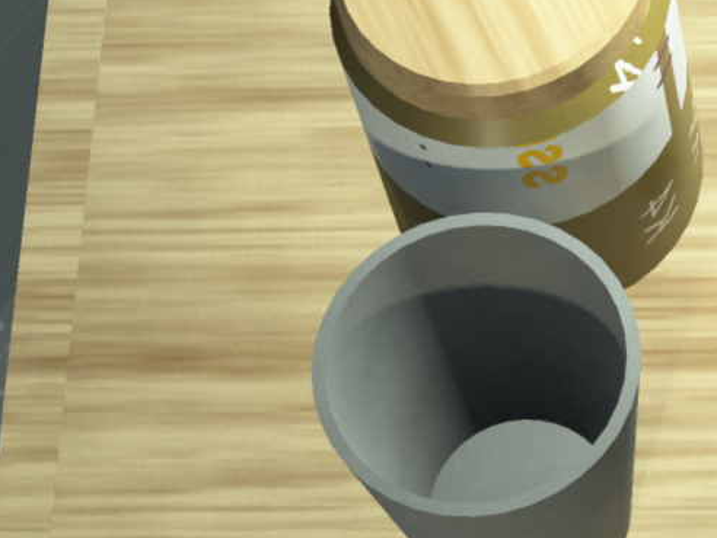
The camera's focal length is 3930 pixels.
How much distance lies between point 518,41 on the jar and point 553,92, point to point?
1.3 cm.
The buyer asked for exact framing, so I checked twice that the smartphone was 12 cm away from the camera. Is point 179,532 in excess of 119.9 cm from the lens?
No.
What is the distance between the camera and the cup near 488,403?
91 cm.
